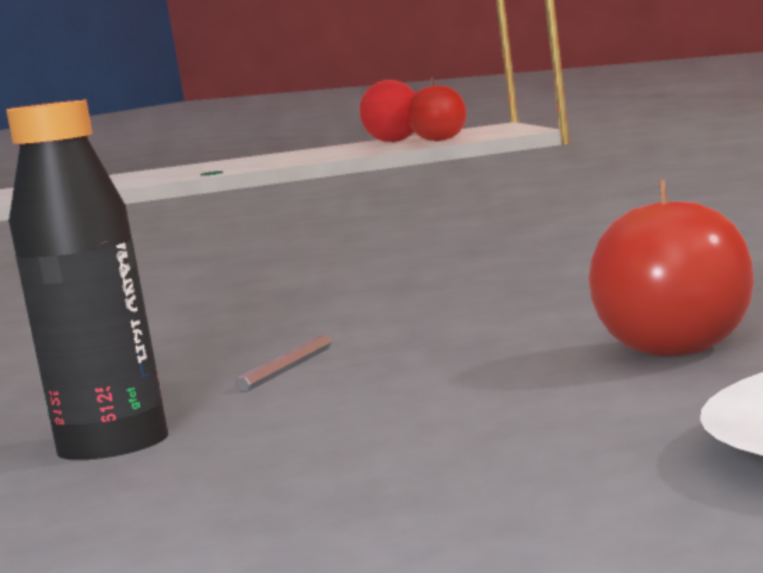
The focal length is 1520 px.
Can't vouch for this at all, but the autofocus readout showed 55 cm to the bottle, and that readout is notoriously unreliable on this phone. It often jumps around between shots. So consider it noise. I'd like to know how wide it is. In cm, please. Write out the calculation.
Depth ≈ 60.5 cm
Opposite edges: (22, 290), (136, 268)
Span in pixels = √((136 − 22)² + (290 − 268)²) = 116 px
Physical span = depth × span in pixels ÷ focal length = 60.5 × 116 ÷ 1520 = 4.6 cm
